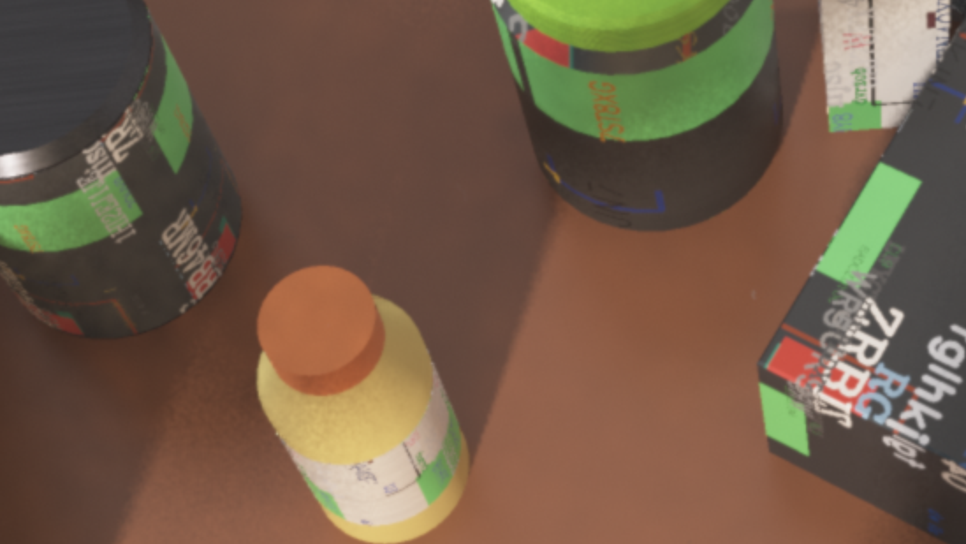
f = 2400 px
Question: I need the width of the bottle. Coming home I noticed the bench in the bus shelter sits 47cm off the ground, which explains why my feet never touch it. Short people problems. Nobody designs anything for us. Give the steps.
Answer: Distance from the camera: about 62.1 cm
Opposite edges: (282, 441), (433, 366)
Size in pixels = sqrt((433 - 282)^2 + (441 - 366)^2) = 169 px
Real size = distance from the camera * size in pixels / focal length = 62.1 * 169 / 2400 = 4.4 cm
